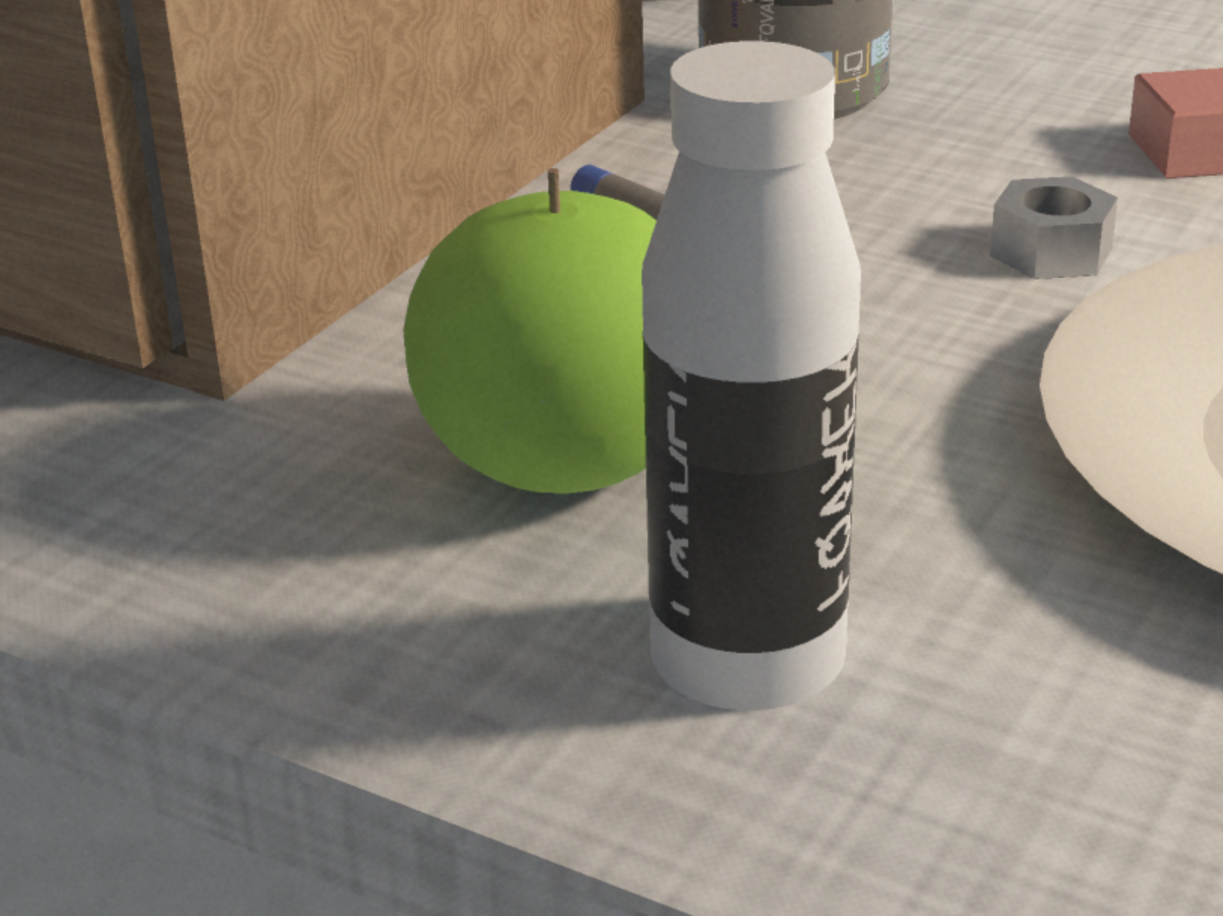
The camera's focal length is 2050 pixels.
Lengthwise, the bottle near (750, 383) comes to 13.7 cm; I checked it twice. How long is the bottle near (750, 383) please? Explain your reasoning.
Real size ~ 13.7 cm, as given
So the length is 13.7 cm.
